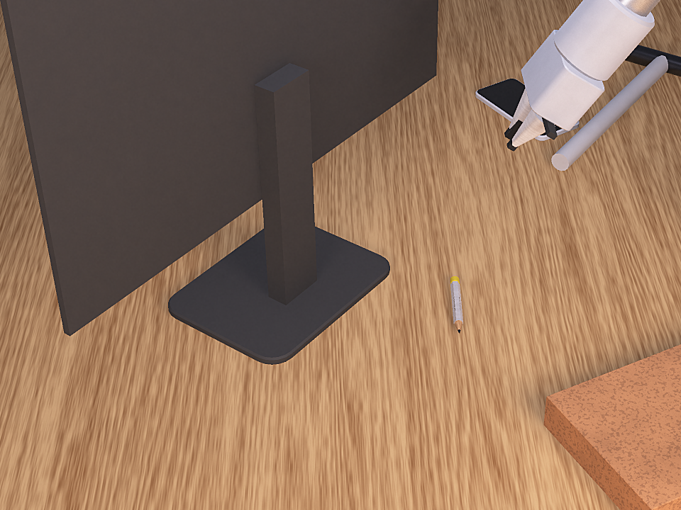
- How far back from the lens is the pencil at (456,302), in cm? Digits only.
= 145.4
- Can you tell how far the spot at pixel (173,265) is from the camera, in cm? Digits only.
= 153.3
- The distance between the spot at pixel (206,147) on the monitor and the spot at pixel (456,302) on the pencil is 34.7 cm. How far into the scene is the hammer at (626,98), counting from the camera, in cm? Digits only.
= 177
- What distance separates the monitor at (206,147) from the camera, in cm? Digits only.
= 128.2
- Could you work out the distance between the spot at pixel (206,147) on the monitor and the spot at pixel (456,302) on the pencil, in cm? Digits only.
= 34.7
